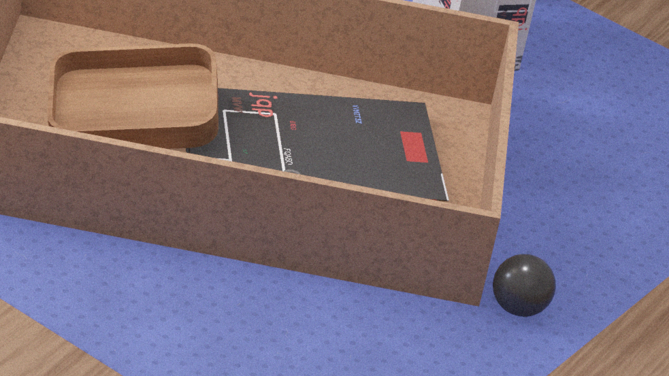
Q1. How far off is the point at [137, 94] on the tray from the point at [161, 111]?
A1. 0.03m.

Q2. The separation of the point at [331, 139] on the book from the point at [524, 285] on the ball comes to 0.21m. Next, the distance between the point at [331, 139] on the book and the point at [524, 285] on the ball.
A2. 0.21m.

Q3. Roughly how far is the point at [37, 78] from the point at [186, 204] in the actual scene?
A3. 0.22m.

